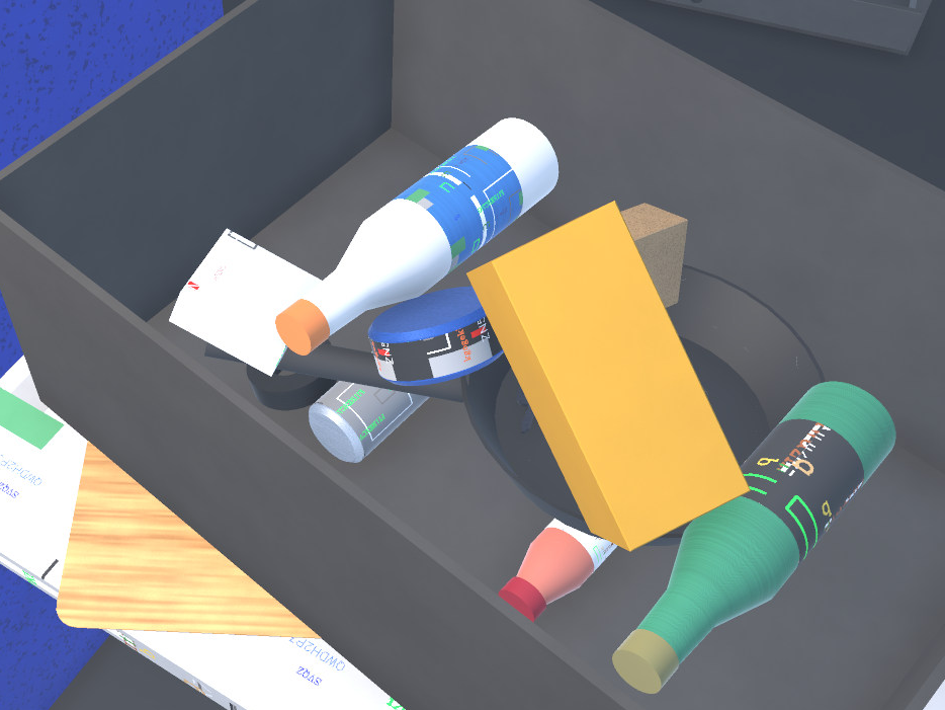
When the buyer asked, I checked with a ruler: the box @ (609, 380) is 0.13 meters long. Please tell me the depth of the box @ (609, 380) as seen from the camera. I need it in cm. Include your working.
Physical span ~ 13.0 cm (from the question)
Edges: (540, 236), (679, 526)
Apparent span = sqrt((679 - 540)**2 + (526 - 236)**2) = 322 px
Focal length ~ 1310 px
Depth = focal length * physical span / apparent span = 1310 * 13.0 / 322 = 52.9 cm
